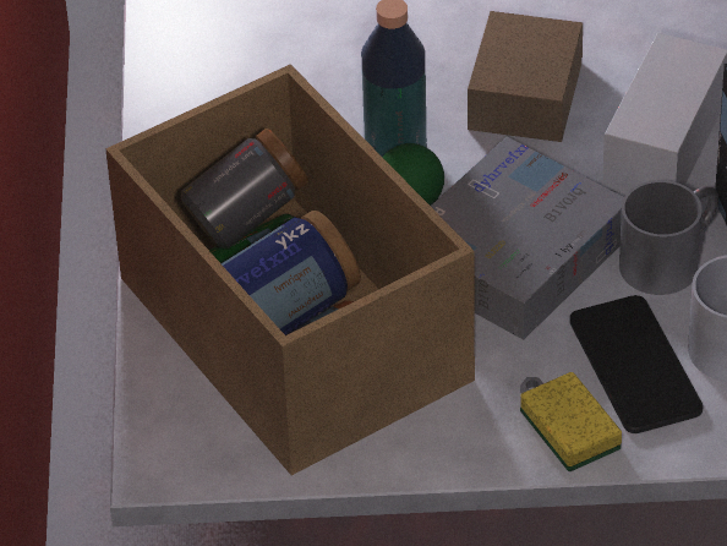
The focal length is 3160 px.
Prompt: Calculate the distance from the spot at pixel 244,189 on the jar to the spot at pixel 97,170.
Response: The distance is about 5.2ft.

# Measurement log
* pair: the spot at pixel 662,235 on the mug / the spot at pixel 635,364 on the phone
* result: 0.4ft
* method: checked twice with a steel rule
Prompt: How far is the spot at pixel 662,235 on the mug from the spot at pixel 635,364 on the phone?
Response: I'll go with the given 0.4ft.

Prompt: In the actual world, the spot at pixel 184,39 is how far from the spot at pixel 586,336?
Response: I get 1.9ft.

